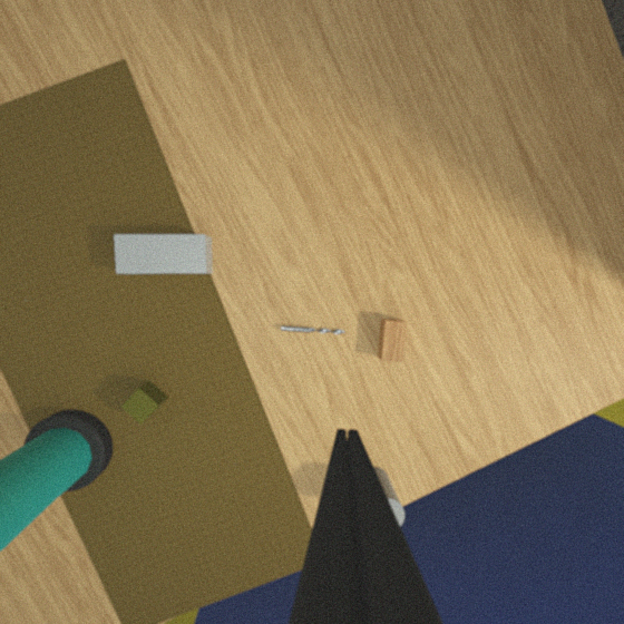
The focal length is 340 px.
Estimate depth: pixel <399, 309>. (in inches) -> It's roughly 15.5 in from the lens.
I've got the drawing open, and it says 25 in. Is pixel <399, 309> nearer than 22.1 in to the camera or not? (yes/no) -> No.
